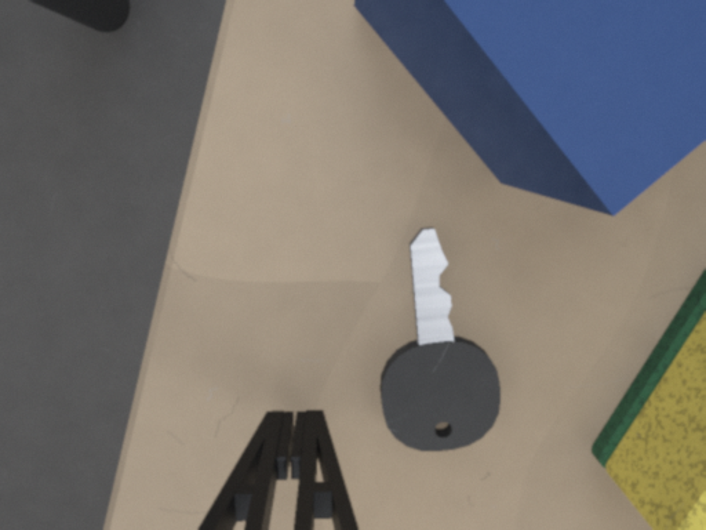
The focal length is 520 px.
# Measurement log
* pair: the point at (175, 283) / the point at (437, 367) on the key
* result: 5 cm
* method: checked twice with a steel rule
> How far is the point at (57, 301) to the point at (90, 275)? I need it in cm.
7.3 cm.
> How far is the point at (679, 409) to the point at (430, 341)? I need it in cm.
4.2 cm.
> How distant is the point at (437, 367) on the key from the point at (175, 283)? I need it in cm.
5 cm.
